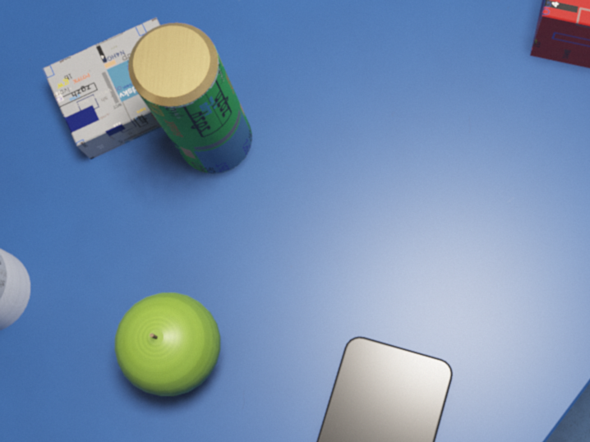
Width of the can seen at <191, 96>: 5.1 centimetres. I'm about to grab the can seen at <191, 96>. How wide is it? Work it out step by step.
Physical size = 5.1 cm (your figure)
Answer: 5.1 cm
